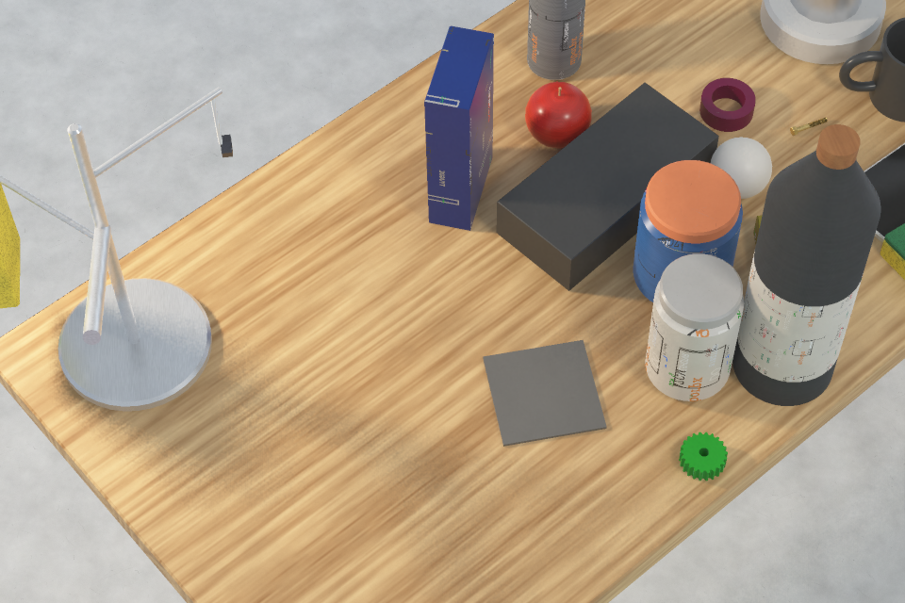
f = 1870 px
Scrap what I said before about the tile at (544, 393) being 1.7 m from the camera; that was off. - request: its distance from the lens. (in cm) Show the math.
Actual size ≈ 9.0 cm
Edge pixels: (493, 401), (594, 384)
Size in the image = √((594 − 493)² + (401 − 384)²) = 102 px
Distance = focal length × actual size / size in the image = 1870 × 9.0 / 102 = 165.0 cm
